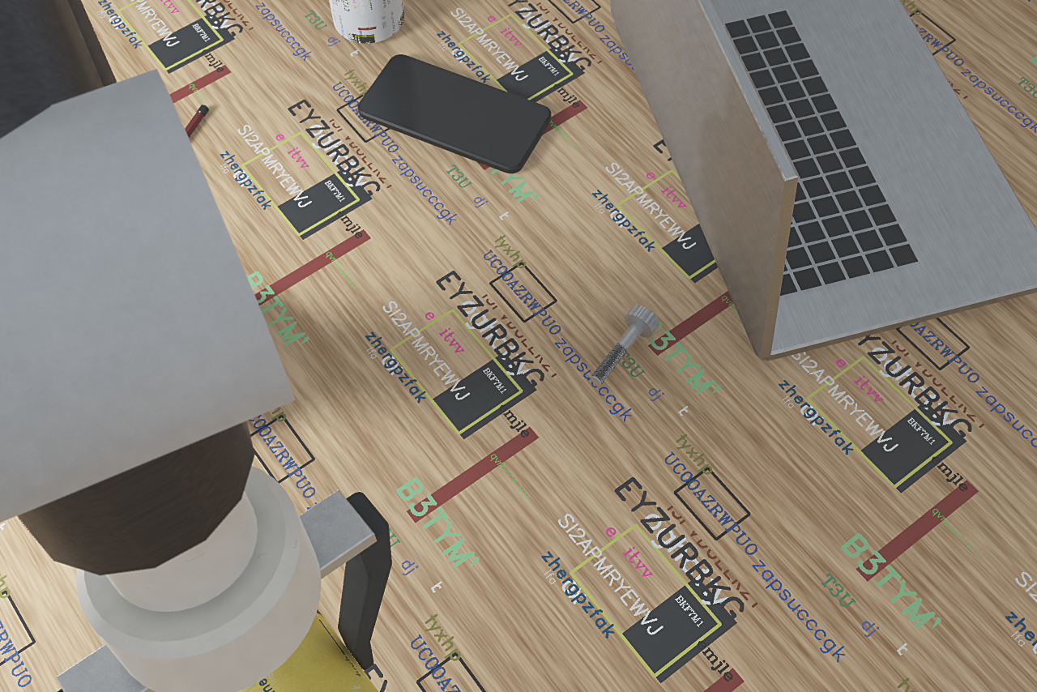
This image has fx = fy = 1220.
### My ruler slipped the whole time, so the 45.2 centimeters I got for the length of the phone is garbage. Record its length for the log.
14.8 centimeters

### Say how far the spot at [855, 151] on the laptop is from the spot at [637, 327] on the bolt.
23.9 centimeters

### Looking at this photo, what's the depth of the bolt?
87.5 centimeters

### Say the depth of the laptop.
95.5 centimeters

